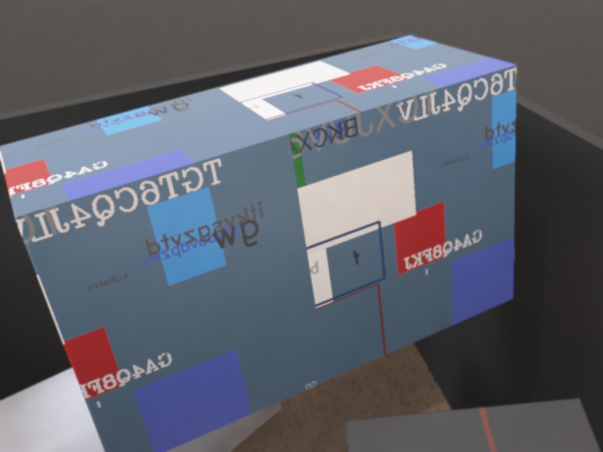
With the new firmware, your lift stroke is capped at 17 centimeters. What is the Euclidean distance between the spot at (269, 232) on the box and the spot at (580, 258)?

15.5 centimeters.

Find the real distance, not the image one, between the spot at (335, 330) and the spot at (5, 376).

22.6 centimeters.

